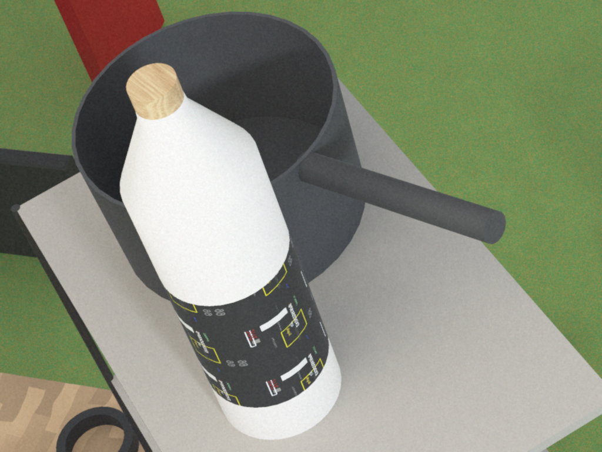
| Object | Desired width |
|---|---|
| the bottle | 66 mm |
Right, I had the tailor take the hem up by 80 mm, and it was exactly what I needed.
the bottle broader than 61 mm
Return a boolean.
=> True
